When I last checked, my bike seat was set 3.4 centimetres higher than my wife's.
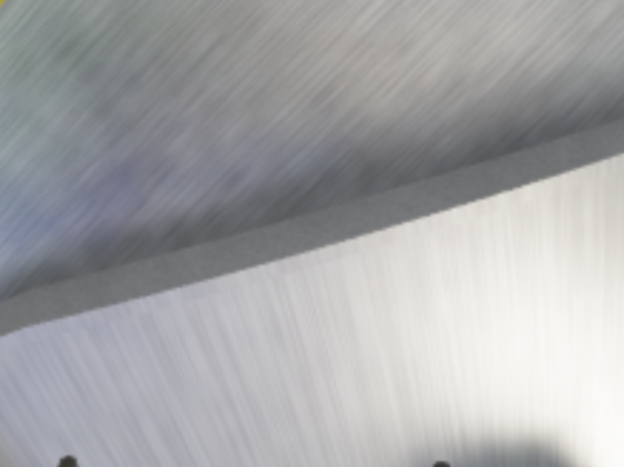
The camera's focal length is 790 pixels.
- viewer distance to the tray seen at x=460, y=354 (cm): 18.5
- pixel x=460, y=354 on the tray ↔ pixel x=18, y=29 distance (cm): 12.2
